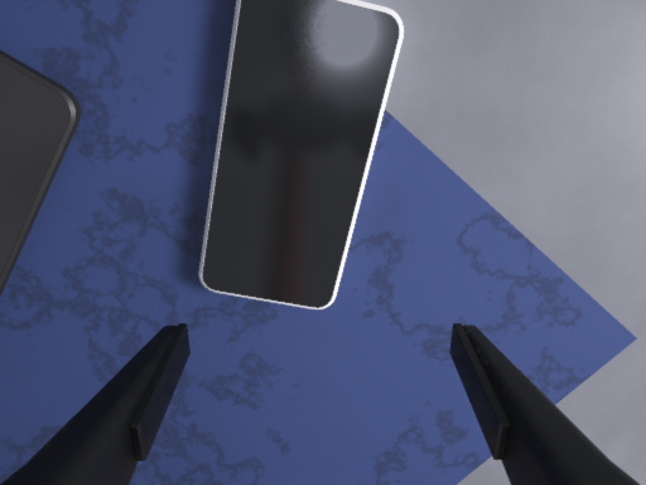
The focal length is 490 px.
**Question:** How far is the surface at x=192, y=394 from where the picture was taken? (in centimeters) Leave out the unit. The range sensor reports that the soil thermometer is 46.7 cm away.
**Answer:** 27.9

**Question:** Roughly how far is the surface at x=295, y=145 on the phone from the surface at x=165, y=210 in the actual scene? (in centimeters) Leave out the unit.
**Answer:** 7.1

